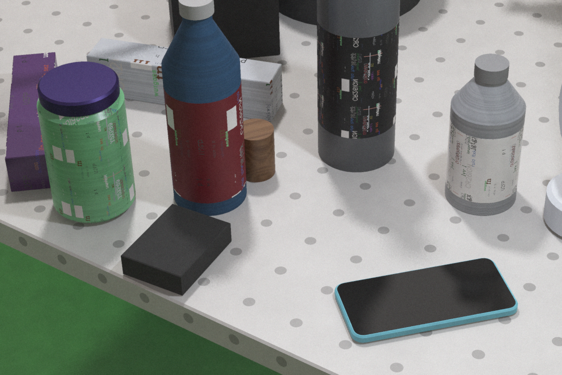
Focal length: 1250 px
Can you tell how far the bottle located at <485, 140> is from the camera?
The camera sees the bottle located at <485, 140> at a depth of 1104 millimeters.
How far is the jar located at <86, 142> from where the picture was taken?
Seen from the camera, the jar located at <86, 142> lies at a depth of 1098 millimeters.
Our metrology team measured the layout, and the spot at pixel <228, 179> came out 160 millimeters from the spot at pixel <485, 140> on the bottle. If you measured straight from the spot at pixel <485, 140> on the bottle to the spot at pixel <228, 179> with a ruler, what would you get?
The spot at pixel <485, 140> on the bottle and the spot at pixel <228, 179> are 160 millimeters apart.
